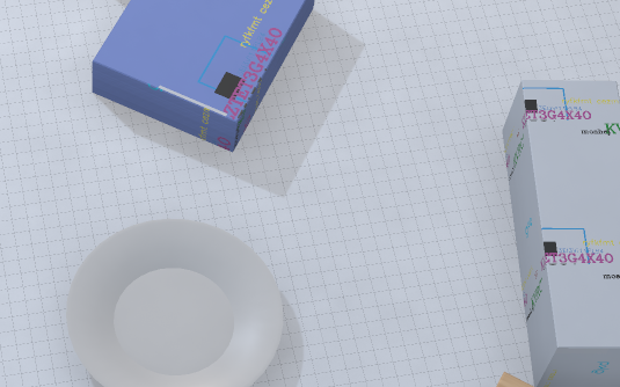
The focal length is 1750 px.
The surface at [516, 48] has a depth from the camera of 139.5 cm.
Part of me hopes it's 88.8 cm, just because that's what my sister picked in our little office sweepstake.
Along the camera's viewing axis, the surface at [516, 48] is 139.5 cm out.
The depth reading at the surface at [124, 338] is 122 cm.
